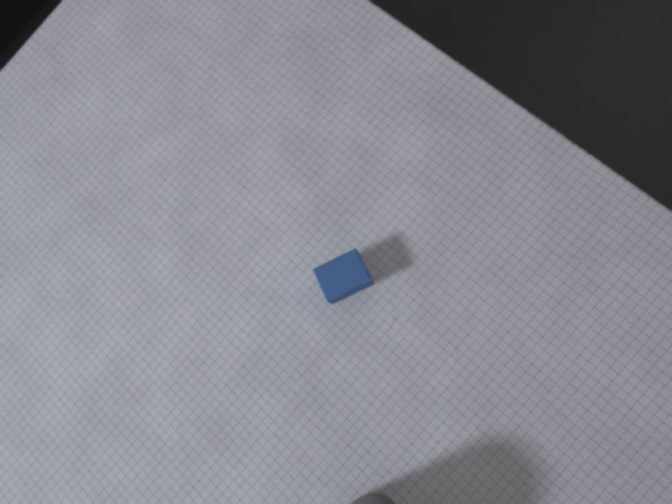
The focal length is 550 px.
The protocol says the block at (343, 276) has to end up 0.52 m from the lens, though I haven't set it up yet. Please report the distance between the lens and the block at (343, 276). 0.49 m
